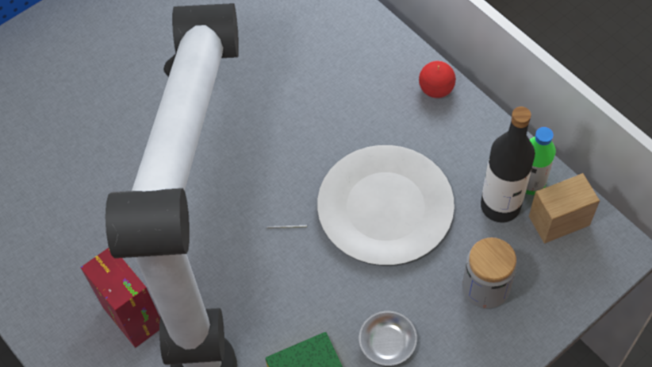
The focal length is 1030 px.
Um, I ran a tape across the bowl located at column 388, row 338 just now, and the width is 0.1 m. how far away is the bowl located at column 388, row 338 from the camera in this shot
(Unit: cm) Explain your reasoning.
Real size ≈ 10.0 cm (as stated)
Opposite edges: (359, 338), (416, 338)
Size in pixels = 416 - 359 = 57 px
Depth = focal length · real size / size in pixels = 1030 · 10.0 / 57 = 180.7 cm
